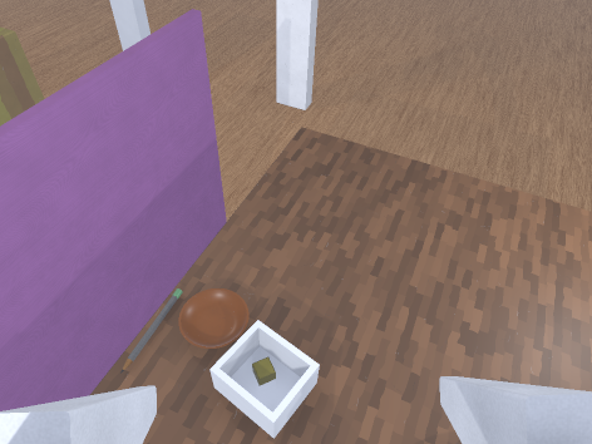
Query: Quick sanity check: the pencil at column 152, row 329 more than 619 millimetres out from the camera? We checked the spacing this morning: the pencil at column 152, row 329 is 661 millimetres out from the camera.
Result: Yes.
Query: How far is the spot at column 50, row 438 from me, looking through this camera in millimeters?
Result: 103 millimetres.
